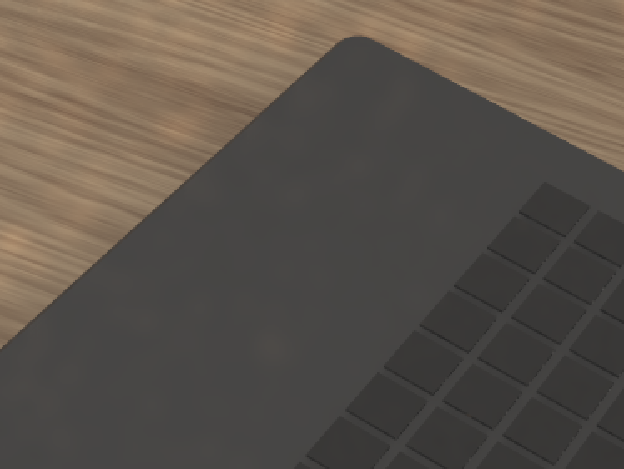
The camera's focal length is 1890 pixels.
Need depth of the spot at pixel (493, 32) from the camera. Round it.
around 64 cm
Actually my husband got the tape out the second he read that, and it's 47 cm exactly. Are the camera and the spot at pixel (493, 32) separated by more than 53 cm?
no
